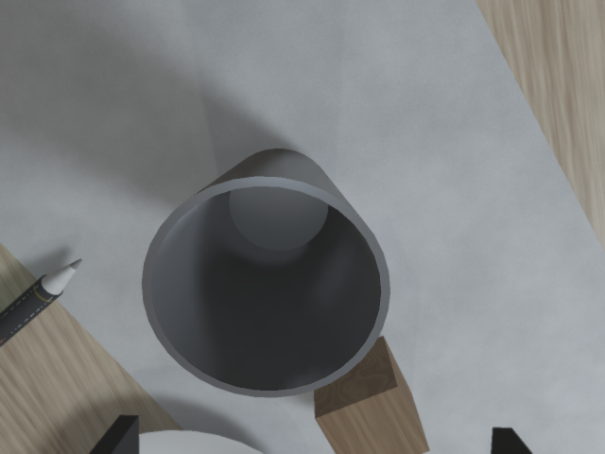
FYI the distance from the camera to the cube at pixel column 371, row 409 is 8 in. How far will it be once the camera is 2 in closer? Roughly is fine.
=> Going by the figure you gave, it's 6 in.
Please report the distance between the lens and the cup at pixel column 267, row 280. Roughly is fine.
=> 8 in from the camera.
